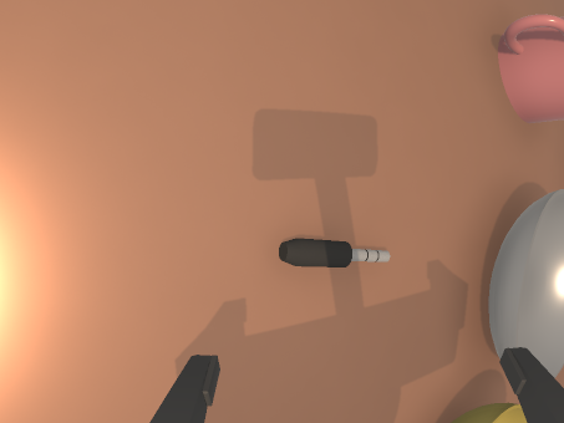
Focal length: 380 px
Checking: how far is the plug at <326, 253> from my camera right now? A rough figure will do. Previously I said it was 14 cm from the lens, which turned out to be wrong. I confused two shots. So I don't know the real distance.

about 18 cm

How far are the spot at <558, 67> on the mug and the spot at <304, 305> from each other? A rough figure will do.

about 26 cm

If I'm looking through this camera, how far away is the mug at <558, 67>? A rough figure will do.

about 23 cm

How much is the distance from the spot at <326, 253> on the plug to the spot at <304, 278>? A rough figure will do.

about 2 cm

